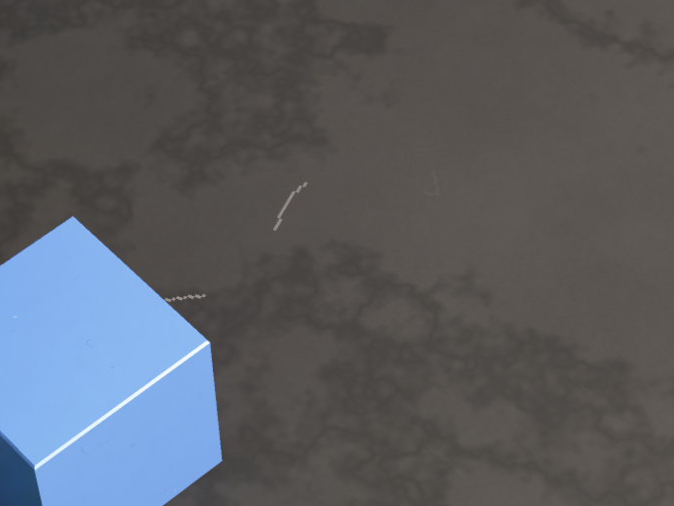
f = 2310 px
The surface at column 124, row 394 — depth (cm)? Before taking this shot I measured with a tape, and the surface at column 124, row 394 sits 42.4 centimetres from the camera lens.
42.4 centimetres
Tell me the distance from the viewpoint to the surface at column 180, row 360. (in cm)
42.9 centimetres
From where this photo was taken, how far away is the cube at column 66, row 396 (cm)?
42.4 centimetres
